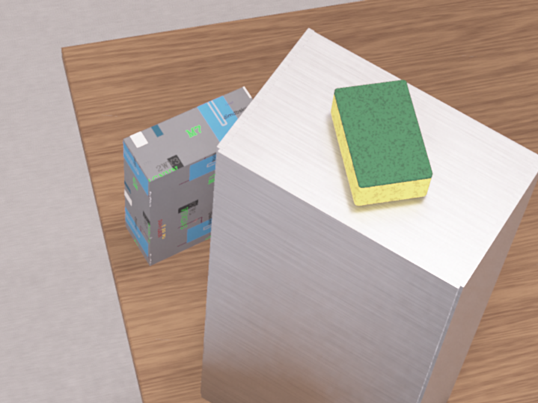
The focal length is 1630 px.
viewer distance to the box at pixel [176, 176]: 1.9 m
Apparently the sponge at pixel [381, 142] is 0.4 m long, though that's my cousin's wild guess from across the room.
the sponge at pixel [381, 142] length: 0.1 m
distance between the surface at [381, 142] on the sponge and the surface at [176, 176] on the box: 0.5 m
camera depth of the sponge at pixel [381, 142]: 1.5 m
